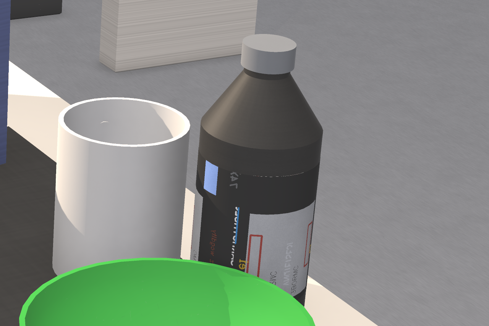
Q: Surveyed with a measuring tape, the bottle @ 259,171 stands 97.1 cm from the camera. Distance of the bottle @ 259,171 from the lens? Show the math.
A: Depth = 97.1 cm (your figure)
Answer: 97.1 cm
